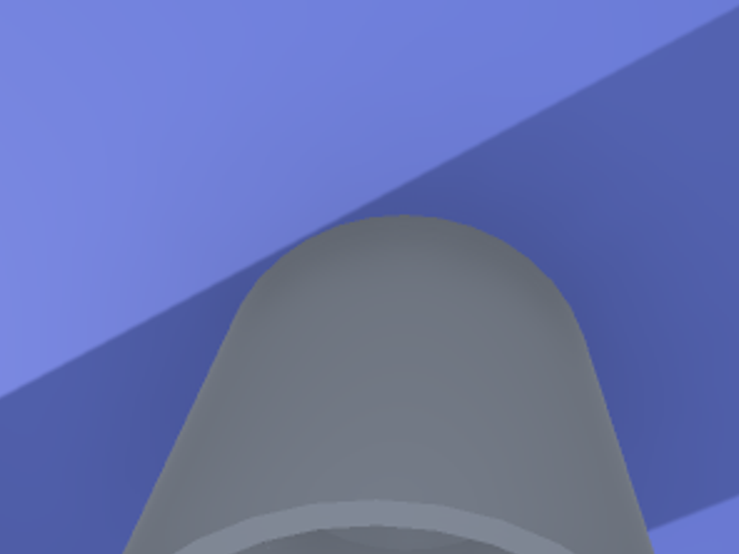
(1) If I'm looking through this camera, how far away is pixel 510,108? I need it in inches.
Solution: 7.7
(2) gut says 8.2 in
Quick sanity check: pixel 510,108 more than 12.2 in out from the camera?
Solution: No.
